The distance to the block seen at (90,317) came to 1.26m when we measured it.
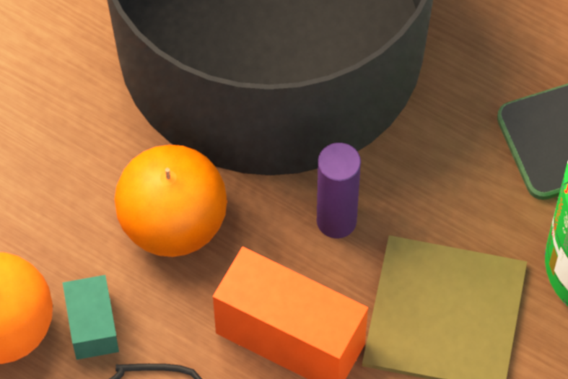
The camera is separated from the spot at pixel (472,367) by 1.27m.
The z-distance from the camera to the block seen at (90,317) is 1.26m.
